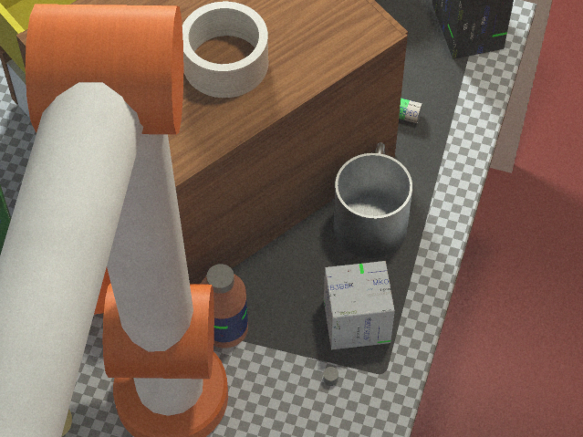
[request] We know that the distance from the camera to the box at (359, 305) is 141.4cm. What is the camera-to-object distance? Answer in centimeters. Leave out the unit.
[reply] 141.4
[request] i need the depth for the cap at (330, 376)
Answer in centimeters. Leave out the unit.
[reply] 144
